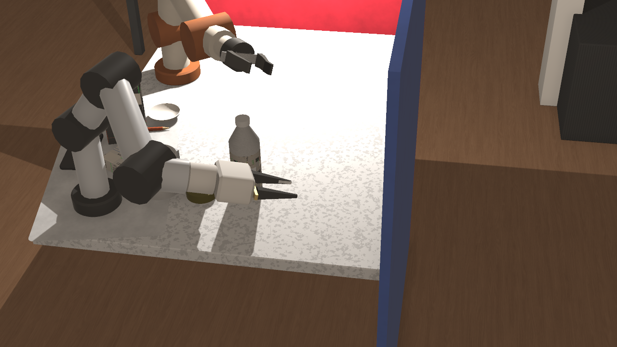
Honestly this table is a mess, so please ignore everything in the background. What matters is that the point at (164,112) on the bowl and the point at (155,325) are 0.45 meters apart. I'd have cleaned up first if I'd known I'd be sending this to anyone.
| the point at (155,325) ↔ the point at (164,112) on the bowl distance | 0.45 meters |
